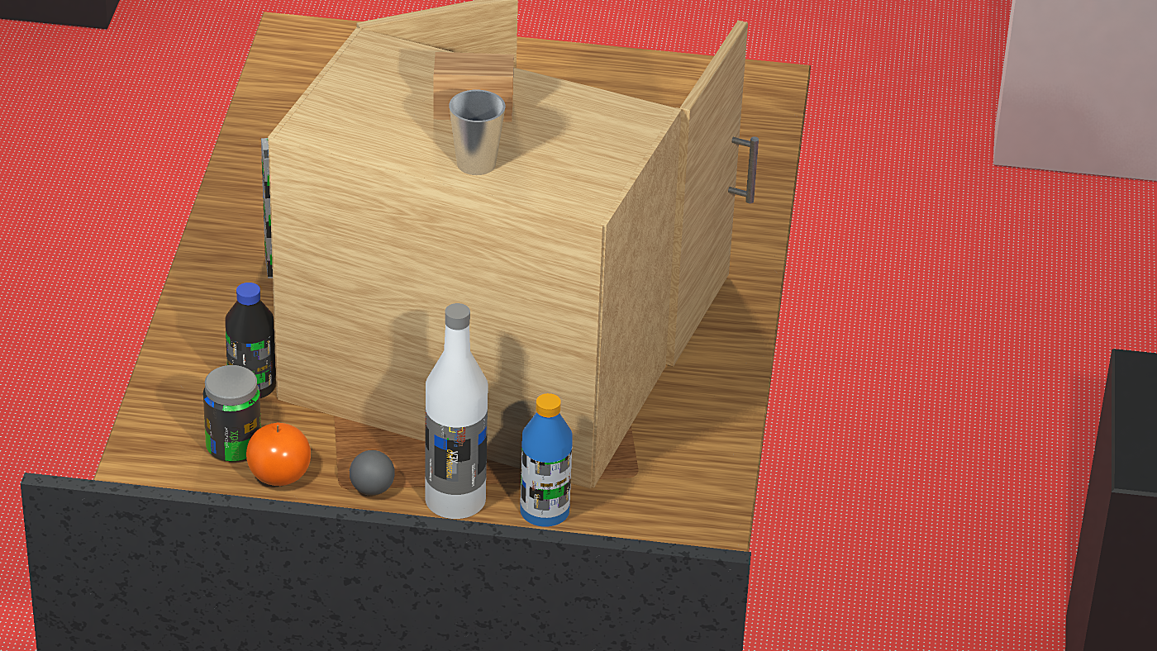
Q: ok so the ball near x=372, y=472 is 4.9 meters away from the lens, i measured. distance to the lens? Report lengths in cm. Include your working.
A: Depth = 490.0 cm (from the question)
No estimate is needed, so the answer is 490.0 cm.
